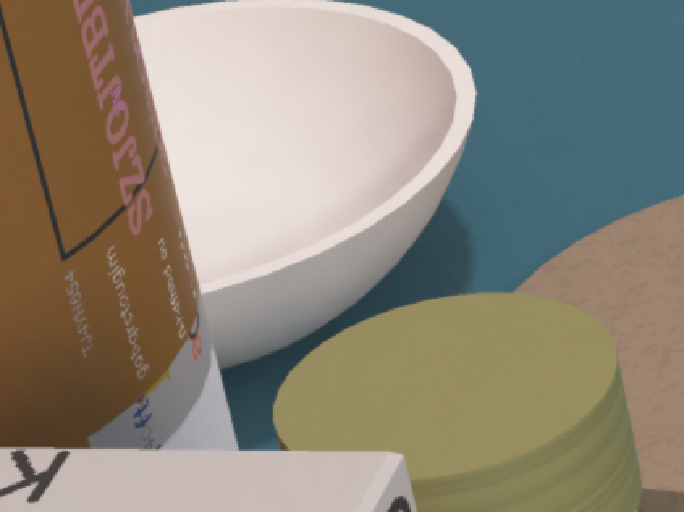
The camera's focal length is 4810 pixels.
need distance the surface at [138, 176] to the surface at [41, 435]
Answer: ~3.7cm
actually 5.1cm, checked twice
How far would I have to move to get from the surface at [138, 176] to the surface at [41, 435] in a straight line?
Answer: 5.1cm
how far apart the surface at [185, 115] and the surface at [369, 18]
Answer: ~5.1cm
